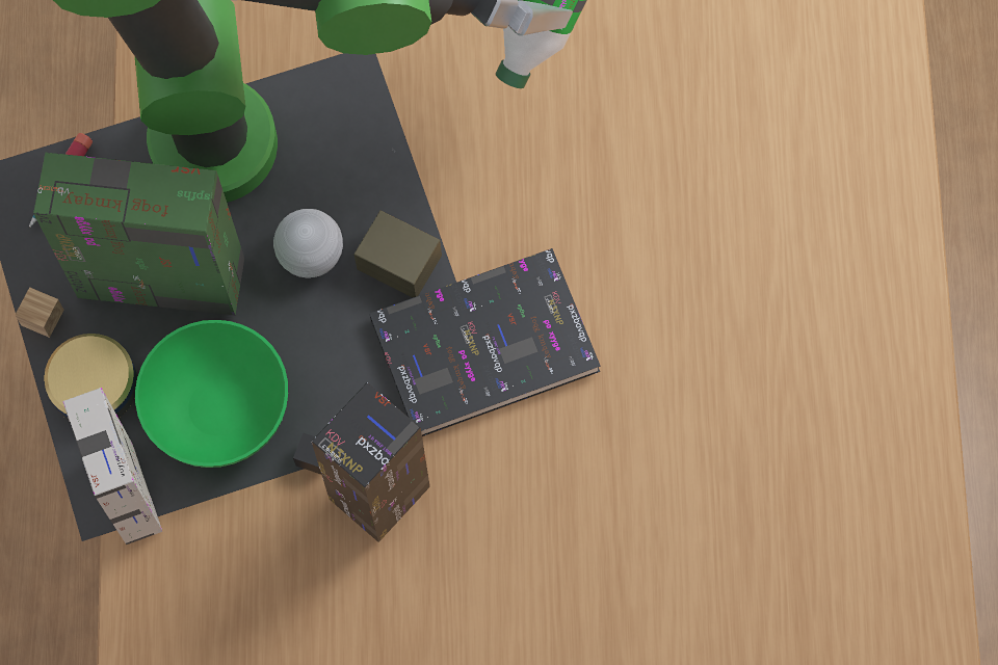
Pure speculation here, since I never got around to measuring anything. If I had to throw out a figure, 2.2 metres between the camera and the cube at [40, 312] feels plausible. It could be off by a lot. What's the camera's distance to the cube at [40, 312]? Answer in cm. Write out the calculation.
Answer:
Physical span ≈ 3.7 cm
Opposite edges: (22, 303), (57, 321)
Span in pixels = √((57 - 22)² + (321 - 303)²) = 39 px
Focal length ≈ 2510 px
Distance from the camera = focal length × physical span / span in pixels = 2510 × 3.7 / 39 = 238.1 cm
